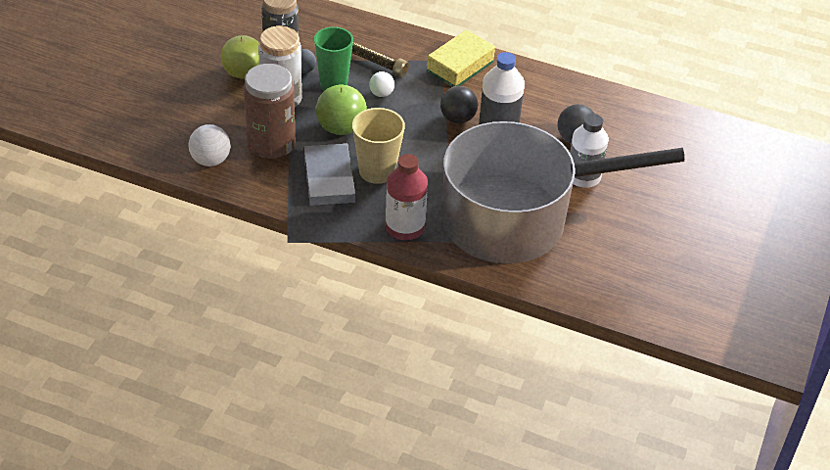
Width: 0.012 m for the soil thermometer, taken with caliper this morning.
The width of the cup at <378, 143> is 0.07 m.
